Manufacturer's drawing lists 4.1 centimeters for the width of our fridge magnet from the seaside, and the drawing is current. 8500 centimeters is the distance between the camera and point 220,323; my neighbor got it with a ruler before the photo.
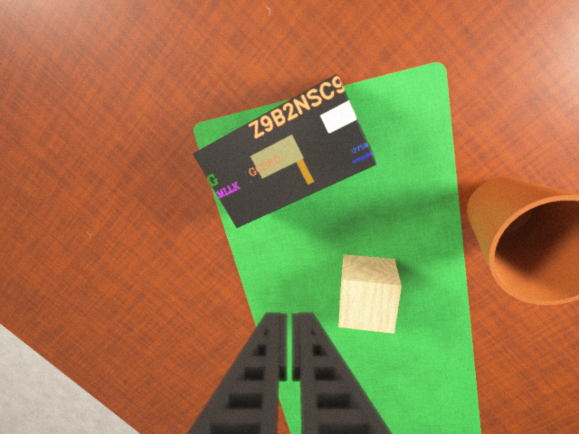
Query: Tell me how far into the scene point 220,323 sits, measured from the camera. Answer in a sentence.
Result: 8500 centimeters can't be right. It looks like about 39.3 centimeters.
